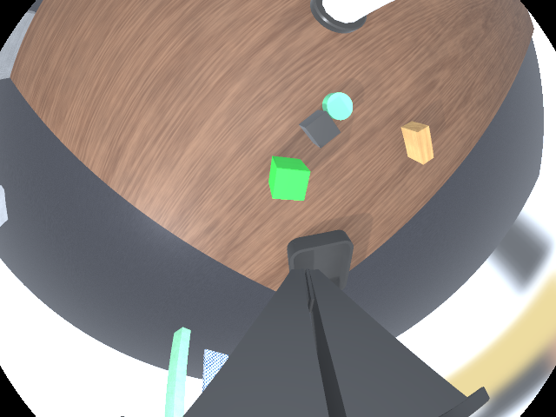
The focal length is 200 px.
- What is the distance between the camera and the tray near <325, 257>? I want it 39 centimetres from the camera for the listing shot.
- approx. 44 centimetres
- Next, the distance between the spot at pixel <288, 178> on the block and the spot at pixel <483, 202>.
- approx. 260 centimetres
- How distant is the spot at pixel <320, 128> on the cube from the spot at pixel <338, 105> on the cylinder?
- approx. 5 centimetres
